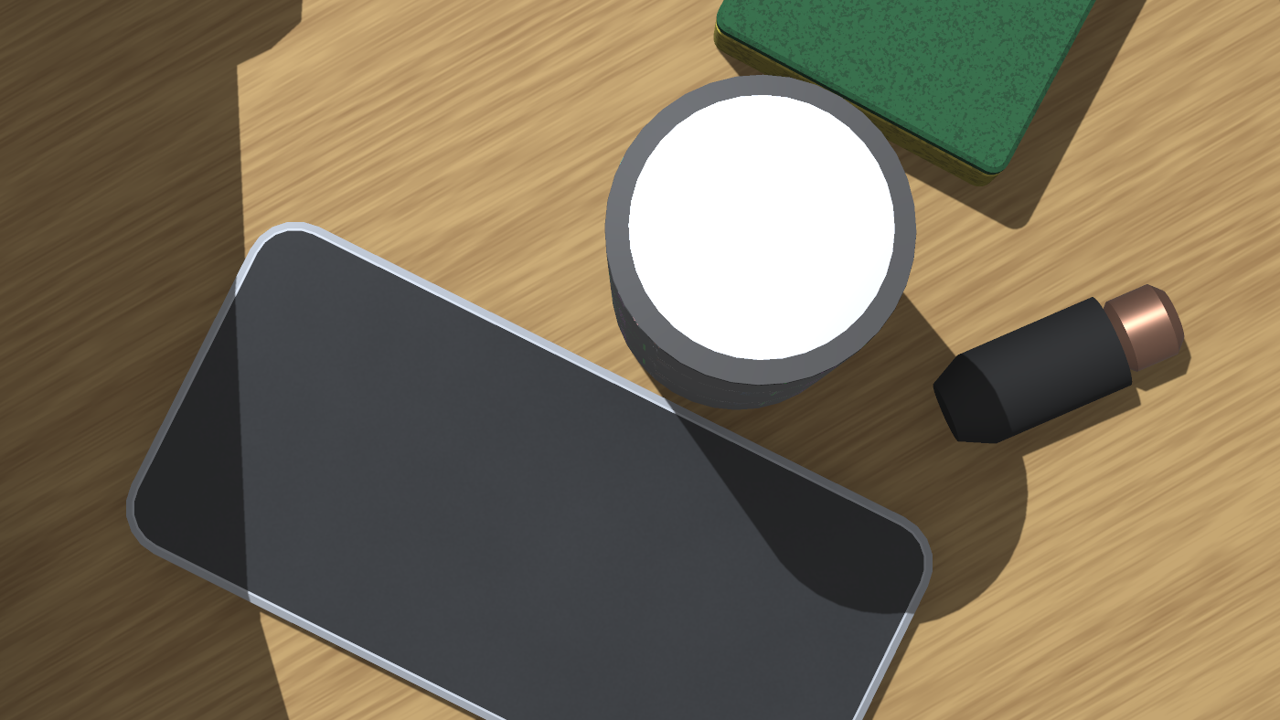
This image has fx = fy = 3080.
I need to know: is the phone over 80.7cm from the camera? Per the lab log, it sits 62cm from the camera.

No

